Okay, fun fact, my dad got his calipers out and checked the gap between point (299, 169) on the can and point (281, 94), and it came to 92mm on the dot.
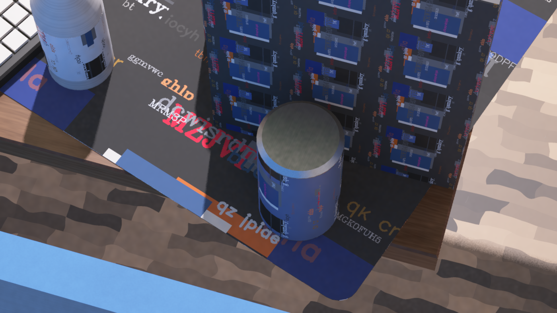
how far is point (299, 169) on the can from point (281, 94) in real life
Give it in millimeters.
92

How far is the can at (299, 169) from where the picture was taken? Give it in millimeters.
964

